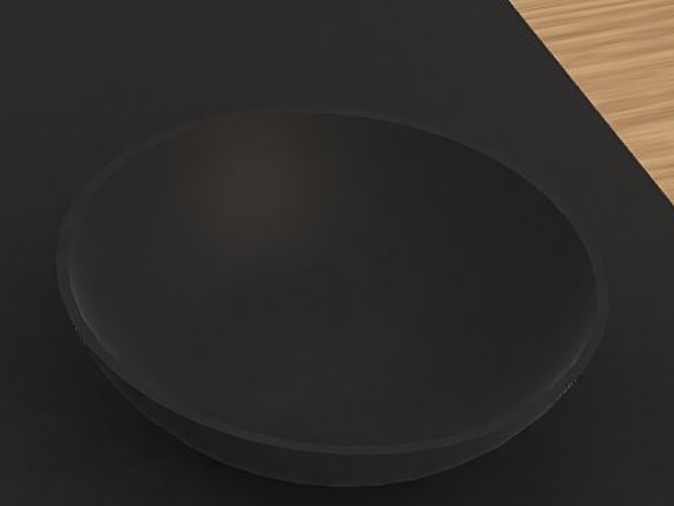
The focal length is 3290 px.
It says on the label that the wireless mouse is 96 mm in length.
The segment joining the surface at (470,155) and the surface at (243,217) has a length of 62 mm.
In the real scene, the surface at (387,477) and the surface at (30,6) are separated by 247 mm, point to point.
